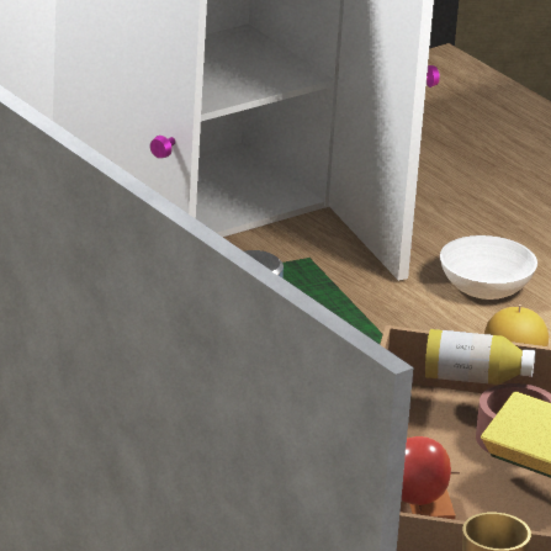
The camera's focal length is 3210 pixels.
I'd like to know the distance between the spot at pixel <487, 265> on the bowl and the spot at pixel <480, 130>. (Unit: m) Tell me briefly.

0.41 metres

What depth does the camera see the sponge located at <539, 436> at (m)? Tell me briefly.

Roughly 3.59 metres from the viewpoint.

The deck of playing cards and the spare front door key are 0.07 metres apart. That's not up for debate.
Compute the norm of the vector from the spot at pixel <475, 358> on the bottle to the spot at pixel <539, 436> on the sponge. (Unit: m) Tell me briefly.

approx 0.17 metres

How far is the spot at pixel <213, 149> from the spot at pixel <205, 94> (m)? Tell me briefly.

About 0.26 metres apart.

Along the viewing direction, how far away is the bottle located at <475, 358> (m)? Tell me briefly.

3.71 metres, roughly.

